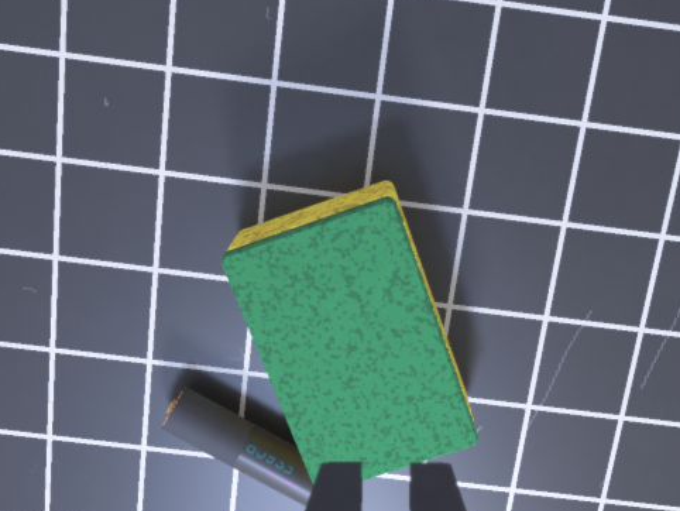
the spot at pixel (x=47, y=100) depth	297 mm
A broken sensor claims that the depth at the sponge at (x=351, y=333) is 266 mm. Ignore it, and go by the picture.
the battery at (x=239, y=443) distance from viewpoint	312 mm
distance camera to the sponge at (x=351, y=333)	278 mm
